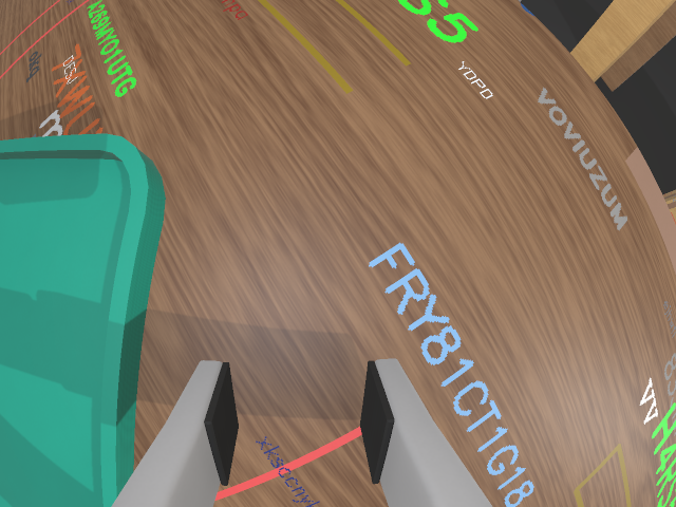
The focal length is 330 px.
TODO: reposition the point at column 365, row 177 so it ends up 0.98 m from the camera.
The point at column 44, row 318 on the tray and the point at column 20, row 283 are 0.022 m apart.
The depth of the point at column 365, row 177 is 0.102 m.
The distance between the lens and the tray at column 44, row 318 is 0.088 m.
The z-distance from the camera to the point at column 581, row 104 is 0.111 m.
